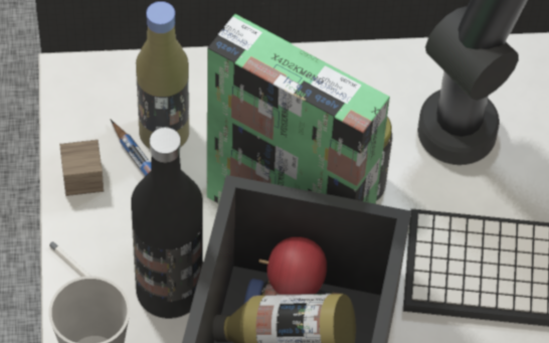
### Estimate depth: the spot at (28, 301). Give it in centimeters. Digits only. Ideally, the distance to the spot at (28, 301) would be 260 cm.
306

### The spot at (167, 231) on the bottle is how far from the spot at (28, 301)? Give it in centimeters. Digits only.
101

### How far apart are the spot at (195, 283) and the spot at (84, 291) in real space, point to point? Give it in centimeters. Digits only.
13

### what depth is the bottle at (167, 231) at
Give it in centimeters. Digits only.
209

